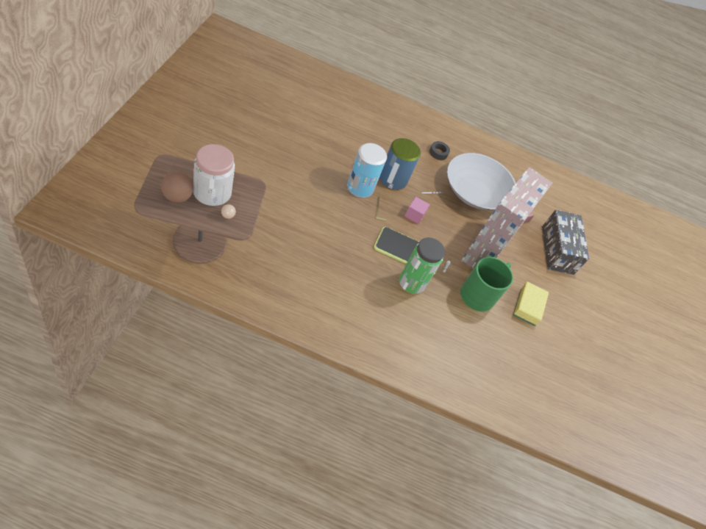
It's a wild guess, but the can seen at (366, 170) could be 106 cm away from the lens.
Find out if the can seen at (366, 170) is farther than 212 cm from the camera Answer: No.
